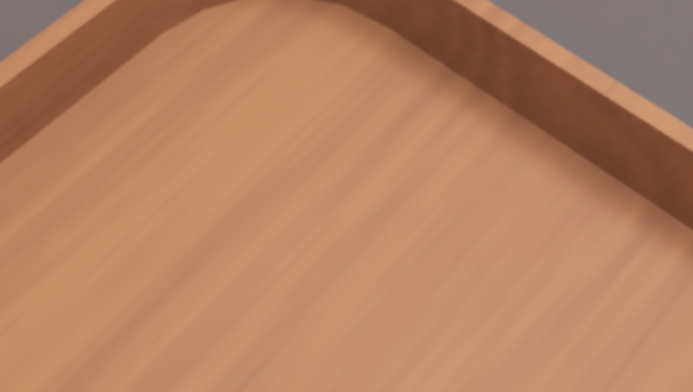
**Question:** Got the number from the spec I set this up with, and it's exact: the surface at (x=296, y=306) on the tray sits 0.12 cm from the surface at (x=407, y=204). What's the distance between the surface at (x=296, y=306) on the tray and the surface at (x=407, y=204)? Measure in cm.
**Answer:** 0.12 cm can't be right. It looks like about 3.3 cm.

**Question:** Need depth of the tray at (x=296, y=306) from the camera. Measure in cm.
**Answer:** 20.4 cm

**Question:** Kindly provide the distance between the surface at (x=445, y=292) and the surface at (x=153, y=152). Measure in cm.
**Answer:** 6.9 cm

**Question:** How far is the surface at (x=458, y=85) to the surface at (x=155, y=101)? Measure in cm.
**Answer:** 6.9 cm

